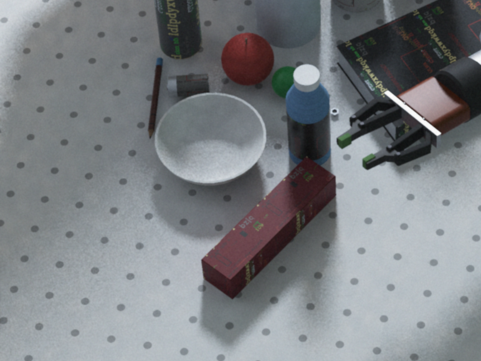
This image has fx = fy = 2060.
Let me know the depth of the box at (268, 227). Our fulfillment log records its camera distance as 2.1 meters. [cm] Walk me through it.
Depth = 210.0 cm, as given
Answer: 210.0 cm
